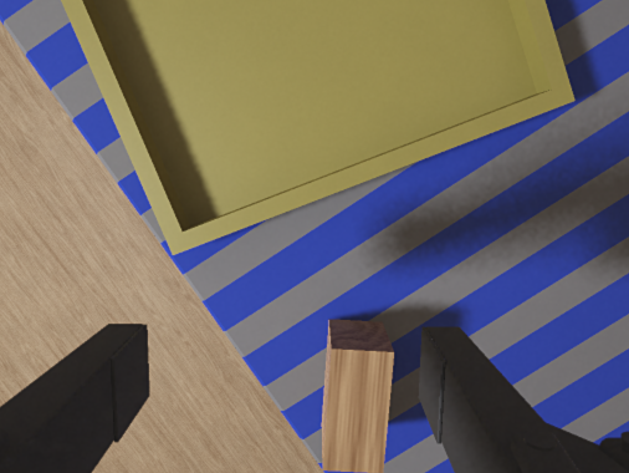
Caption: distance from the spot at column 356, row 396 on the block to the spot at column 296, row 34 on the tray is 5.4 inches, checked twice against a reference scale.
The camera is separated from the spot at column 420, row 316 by 8.3 inches.
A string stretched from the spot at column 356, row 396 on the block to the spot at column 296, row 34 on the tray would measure 5.4 inches.
